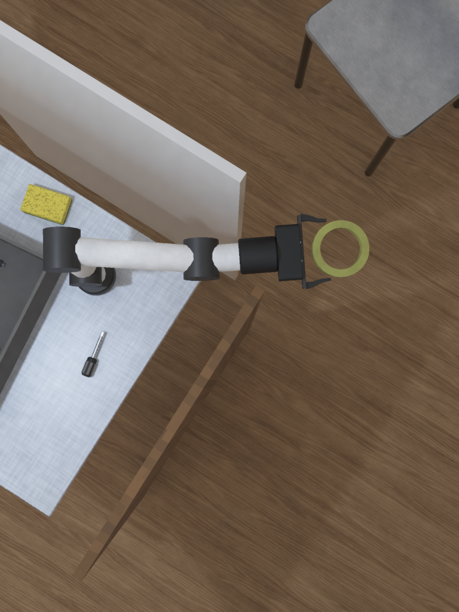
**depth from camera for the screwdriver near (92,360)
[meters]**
1.77

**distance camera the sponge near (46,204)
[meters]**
1.79

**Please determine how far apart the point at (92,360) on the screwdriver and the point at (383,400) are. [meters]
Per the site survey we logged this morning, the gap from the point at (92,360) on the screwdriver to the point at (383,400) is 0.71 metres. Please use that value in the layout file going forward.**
0.71

